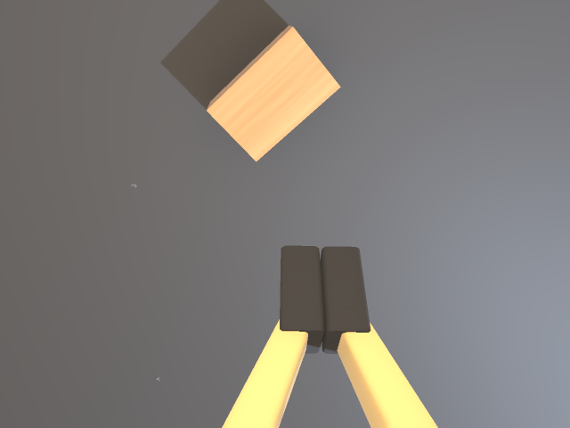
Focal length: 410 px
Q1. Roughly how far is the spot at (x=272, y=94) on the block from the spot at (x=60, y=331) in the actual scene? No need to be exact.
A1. roughly 20cm

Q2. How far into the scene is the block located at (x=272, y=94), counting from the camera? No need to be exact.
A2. roughly 18cm

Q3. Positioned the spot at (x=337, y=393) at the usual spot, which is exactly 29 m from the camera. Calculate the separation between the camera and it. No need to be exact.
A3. 29 m can't be right. It looks like about 29cm.

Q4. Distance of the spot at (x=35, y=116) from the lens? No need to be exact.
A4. roughly 20cm

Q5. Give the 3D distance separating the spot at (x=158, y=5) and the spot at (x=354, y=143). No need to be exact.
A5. roughly 11cm

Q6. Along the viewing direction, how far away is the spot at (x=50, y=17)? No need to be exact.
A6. roughly 18cm

